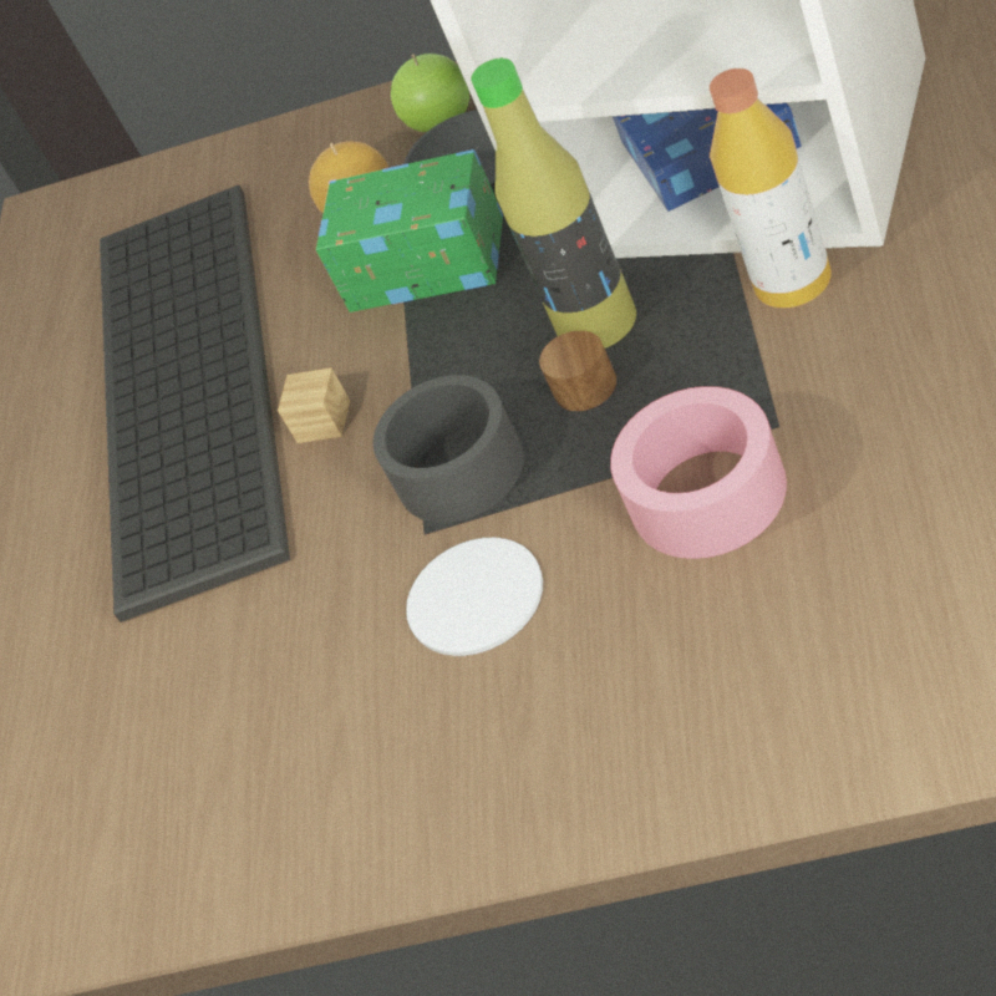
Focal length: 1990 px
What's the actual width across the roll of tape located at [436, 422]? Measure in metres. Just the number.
0.09
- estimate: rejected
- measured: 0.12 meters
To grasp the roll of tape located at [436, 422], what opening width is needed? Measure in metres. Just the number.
0.12
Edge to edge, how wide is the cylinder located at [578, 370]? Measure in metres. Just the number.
0.06
